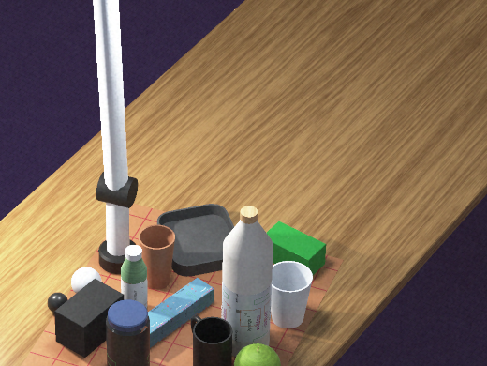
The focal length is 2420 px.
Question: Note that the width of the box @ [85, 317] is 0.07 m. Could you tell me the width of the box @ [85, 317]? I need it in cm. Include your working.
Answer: True span ≈ 7.0 cm (from the question)
So the width is 7.0 cm.
